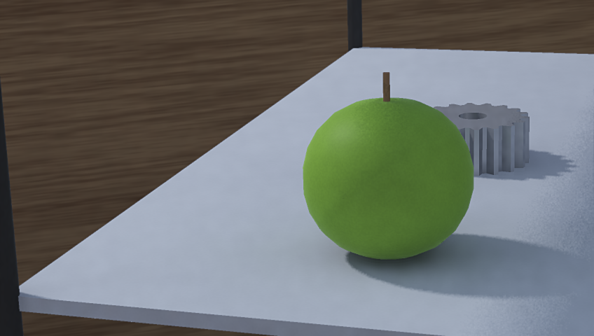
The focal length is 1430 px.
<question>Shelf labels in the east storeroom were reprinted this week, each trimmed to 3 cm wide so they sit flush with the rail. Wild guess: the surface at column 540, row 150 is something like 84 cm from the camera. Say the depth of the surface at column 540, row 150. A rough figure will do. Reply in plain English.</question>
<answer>The surface at column 540, row 150 is at a depth of 64 cm.</answer>
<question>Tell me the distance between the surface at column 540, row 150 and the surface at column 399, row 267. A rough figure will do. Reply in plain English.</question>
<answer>Straight-line distance, the surface at column 540, row 150 to the surface at column 399, row 267: 17 cm.</answer>
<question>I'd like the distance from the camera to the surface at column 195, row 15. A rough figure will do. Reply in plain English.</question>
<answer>The surface at column 195, row 15 is at a depth of 104 cm.</answer>
